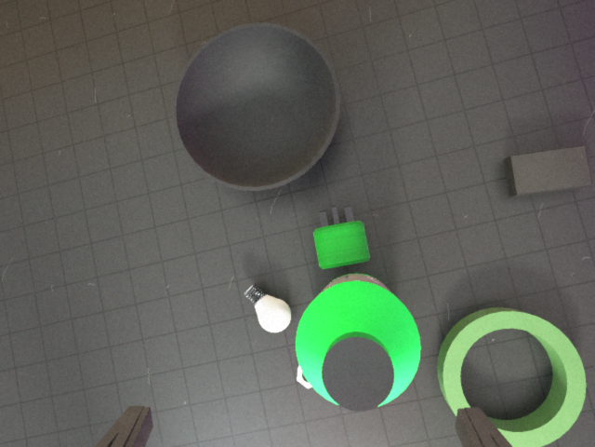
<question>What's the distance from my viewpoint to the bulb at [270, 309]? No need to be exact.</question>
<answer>0.35 meters.</answer>
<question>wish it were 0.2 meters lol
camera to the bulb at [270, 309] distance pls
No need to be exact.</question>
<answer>0.35 meters.</answer>
